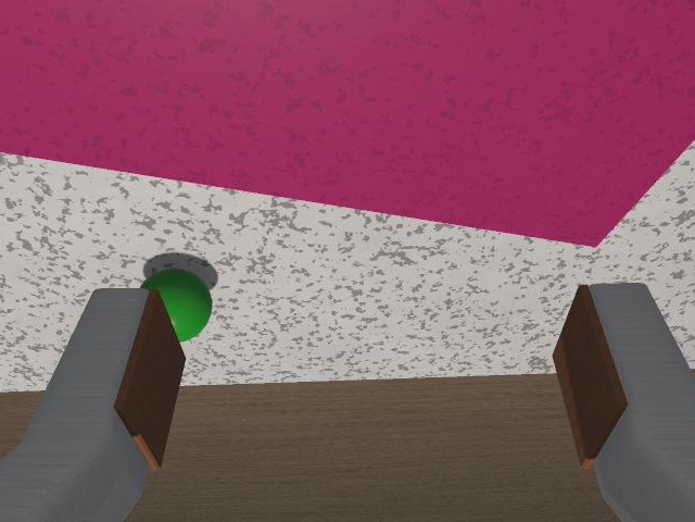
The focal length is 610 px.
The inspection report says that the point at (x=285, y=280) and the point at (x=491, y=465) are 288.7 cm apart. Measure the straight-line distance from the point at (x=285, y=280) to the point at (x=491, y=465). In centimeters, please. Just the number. 288.7
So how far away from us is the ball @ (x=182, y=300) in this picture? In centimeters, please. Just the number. 34.7
